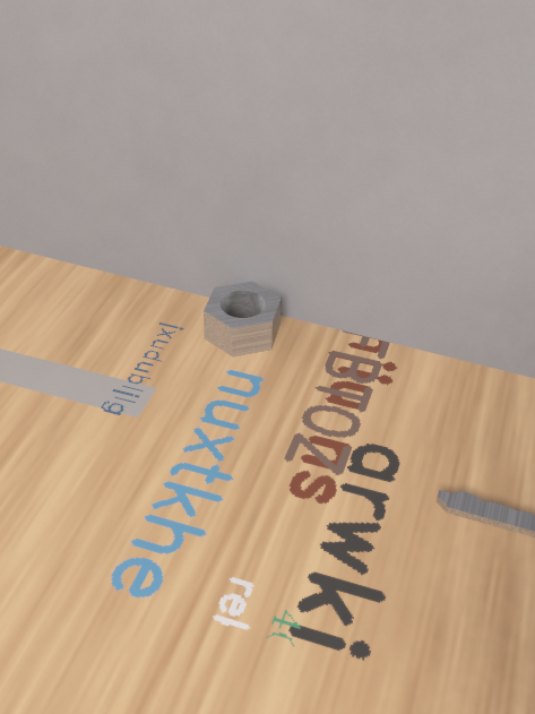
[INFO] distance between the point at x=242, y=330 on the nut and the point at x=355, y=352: 3.2 cm.
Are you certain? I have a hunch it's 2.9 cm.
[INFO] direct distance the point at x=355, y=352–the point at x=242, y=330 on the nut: 3.2 cm.
